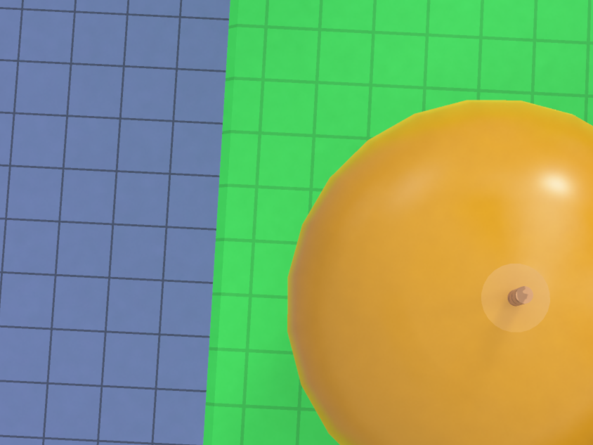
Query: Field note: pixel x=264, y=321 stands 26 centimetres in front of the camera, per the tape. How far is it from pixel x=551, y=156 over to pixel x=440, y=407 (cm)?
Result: about 4.3 centimetres
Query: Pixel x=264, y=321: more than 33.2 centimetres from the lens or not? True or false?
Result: false
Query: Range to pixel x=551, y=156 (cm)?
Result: about 20.1 centimetres
